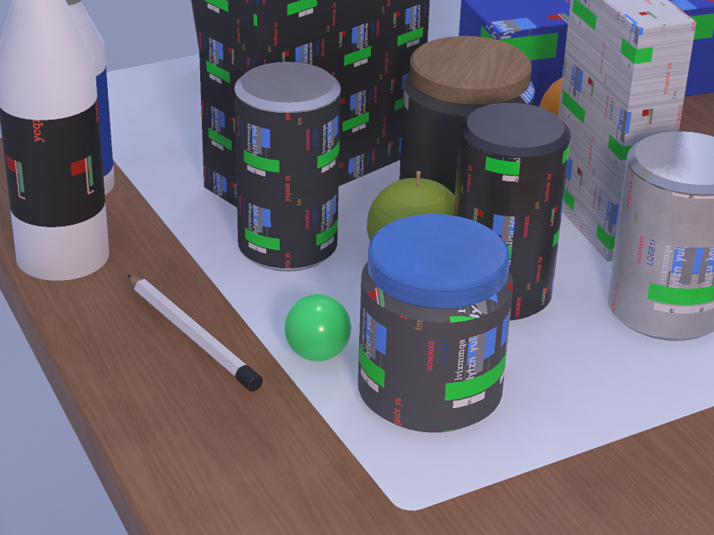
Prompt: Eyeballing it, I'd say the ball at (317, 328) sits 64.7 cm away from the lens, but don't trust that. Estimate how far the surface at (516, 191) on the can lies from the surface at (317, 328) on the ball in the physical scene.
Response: 14.1 cm

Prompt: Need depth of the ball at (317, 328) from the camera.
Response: 85.9 cm

